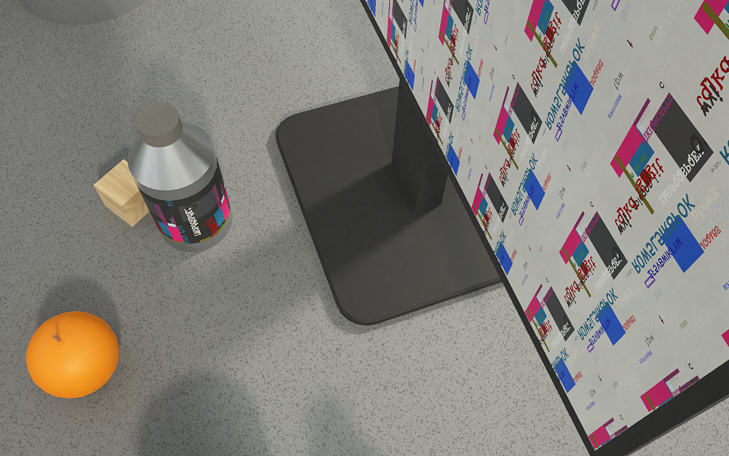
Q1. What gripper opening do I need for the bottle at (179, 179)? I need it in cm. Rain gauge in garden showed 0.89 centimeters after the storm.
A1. Something like 6.1 centimeters.

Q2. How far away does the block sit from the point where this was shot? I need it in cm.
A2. Roughly 56.8 centimeters from the viewpoint.

